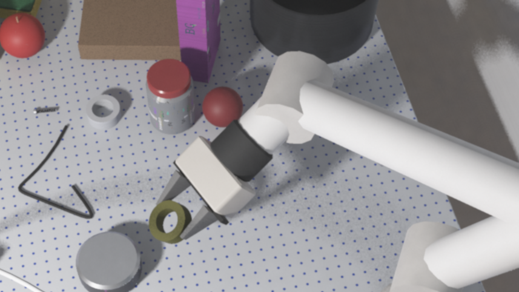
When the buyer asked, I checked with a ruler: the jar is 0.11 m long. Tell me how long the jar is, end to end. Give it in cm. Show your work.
Physical size = 11.0 cm (as stated)
So the length is 11.0 cm.
